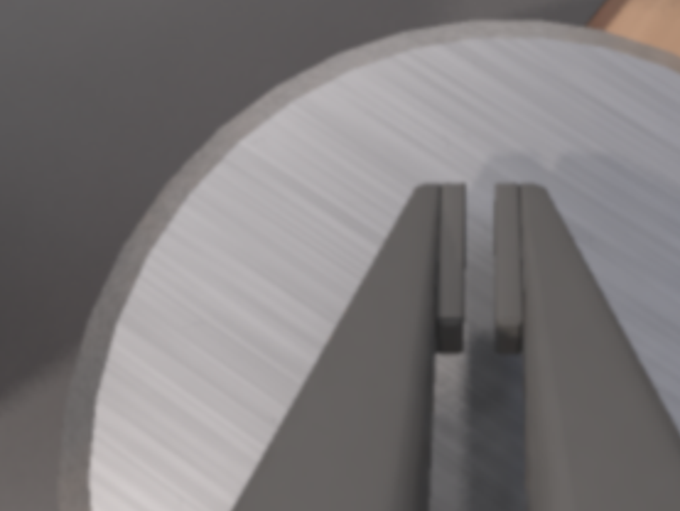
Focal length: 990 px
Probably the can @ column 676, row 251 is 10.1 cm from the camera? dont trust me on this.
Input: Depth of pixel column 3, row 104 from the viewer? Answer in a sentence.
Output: Measured from the camera, pixel column 3, row 104 is 14.1 cm away.
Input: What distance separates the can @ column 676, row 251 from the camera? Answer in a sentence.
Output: In camera coordinates, the can @ column 676, row 251 has a depth of 9.3 cm.
